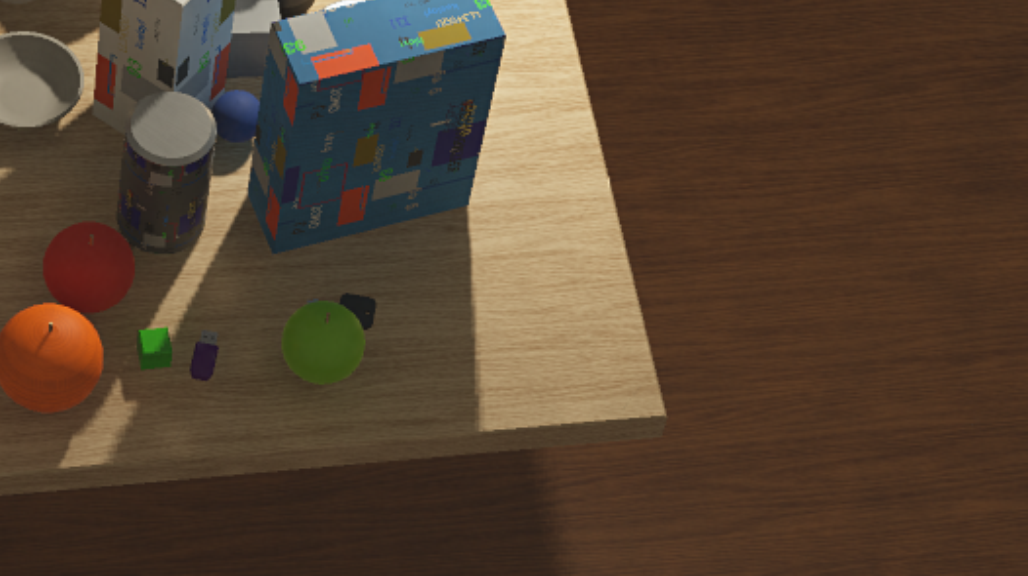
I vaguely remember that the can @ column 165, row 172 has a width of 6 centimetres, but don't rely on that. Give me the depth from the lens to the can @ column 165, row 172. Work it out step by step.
Real span ~ 6.5 cm
Edges: (121, 167), (211, 178)
Apparent span = sqrt((211 - 121)**2 + (178 - 167)**2) = 91 px
Focal length ~ 3750 px
Depth = focal length * real span / apparent span = 3750 * 6.5 / 91 = 267.9 cm
